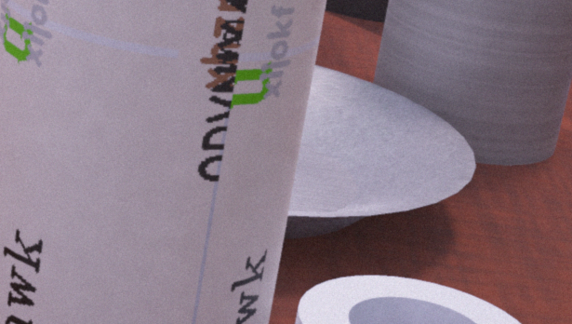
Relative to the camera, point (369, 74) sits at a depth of 625 millimetres.
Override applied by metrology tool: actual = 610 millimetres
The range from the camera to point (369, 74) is 610 millimetres.
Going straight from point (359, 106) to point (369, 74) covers 89 millimetres.
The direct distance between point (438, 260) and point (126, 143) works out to 162 millimetres.
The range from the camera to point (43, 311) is 327 millimetres.
